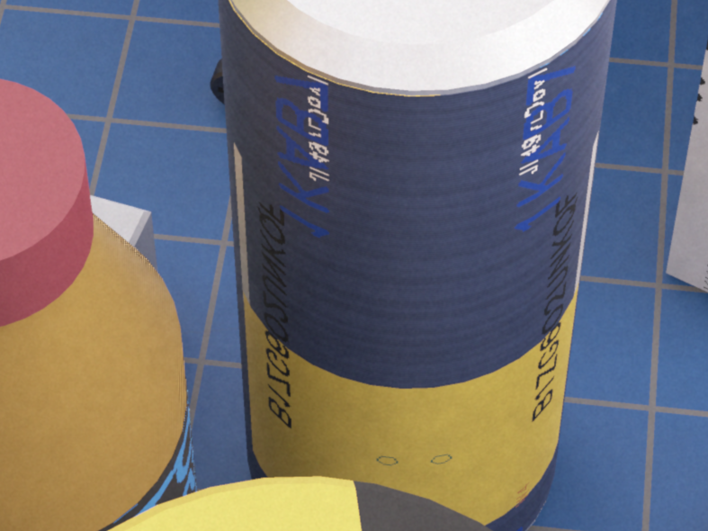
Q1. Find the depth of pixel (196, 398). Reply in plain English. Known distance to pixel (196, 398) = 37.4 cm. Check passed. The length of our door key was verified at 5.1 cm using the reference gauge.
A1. The camera is 37.4 cm from pixel (196, 398).

